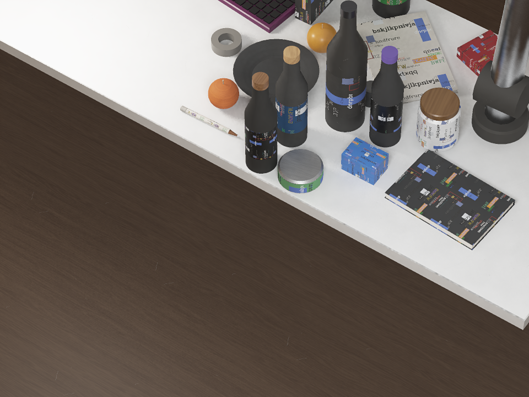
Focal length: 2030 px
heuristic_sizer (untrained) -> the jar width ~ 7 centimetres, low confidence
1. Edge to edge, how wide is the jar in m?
0.08 meters
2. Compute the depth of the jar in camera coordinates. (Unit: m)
3.75 meters
